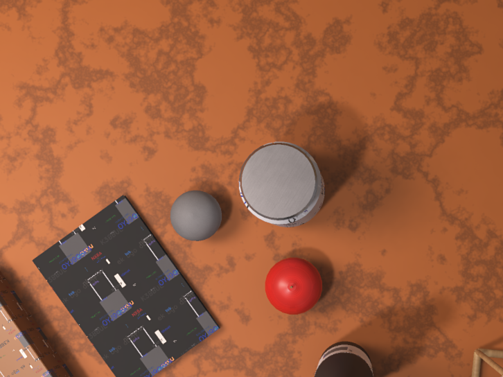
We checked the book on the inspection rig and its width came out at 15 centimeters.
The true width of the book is 15 centimeters.
